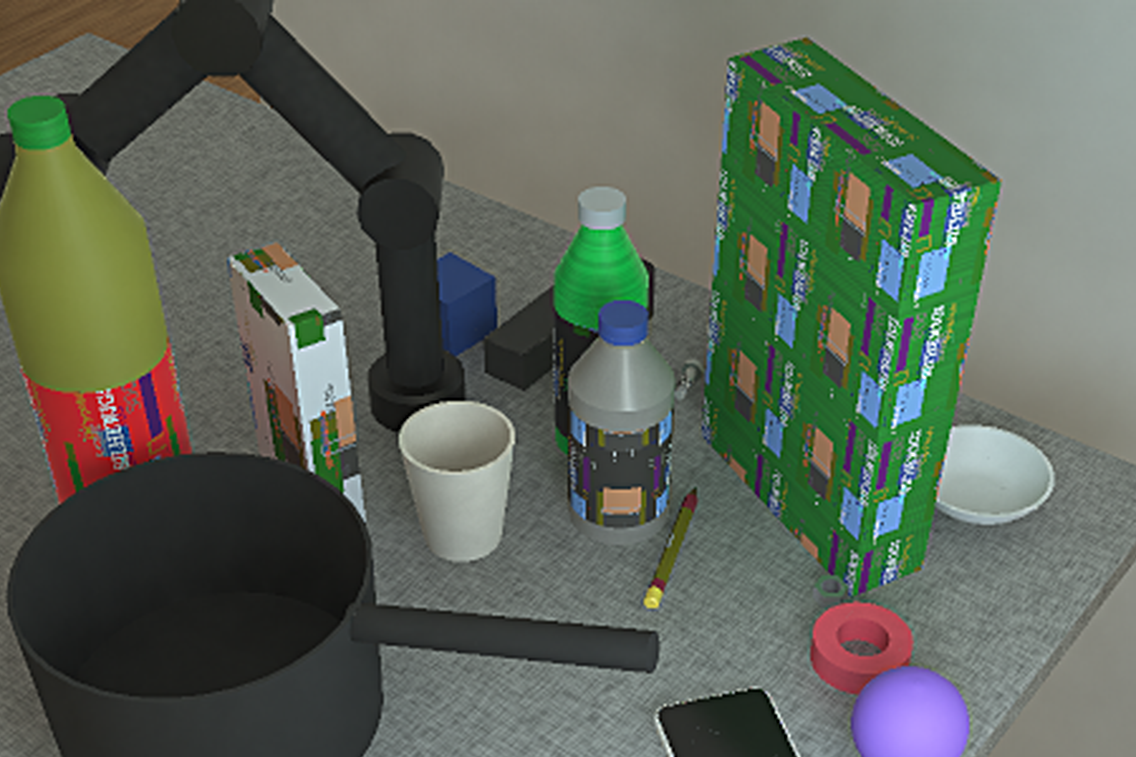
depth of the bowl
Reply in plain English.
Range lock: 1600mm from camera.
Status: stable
Depth: 1600mm.
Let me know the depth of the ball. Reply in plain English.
The camera is 1280mm from the ball.
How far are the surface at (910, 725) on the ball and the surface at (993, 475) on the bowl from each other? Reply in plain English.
412mm
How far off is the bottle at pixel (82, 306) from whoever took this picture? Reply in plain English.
It's 1298mm away.
